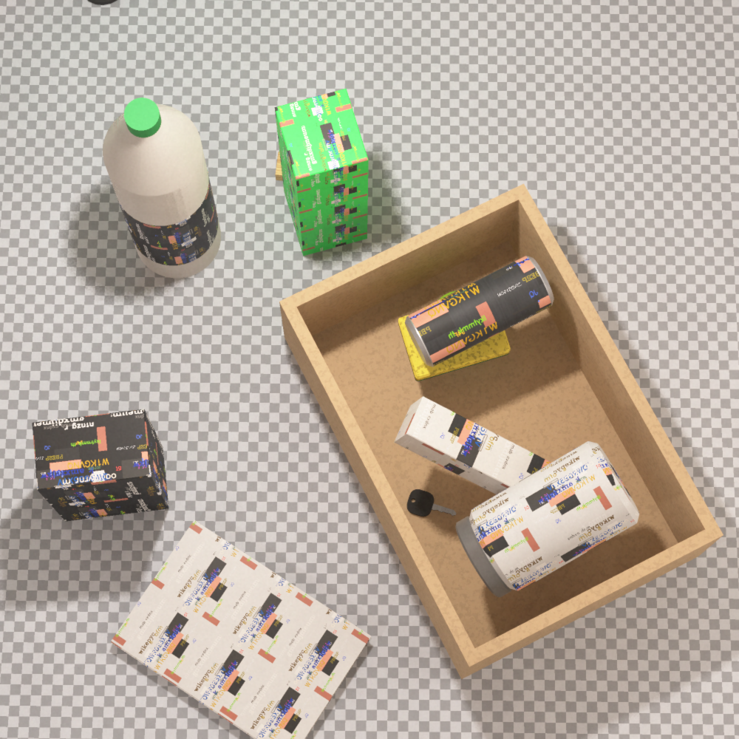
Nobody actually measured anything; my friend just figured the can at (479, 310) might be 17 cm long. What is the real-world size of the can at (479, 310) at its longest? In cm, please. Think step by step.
Depth ≈ 162.5 cm
Opposite edges: (414, 344), (546, 277)
Size in pixels = sqrt((546 - 414)^2 + (344 - 277)^2) = 148 px
Focal length ≈ 1760 px
Physical size = depth * size in pixels / focal length = 162.5 * 148 / 1760 = 13.7 cm
